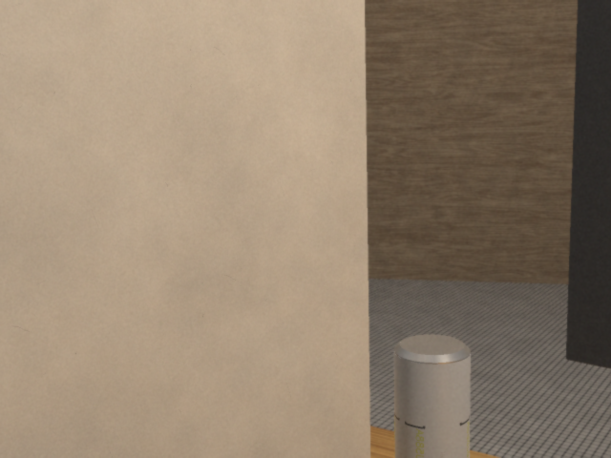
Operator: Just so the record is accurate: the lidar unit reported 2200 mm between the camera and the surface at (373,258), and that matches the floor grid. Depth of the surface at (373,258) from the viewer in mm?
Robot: 2200 mm.
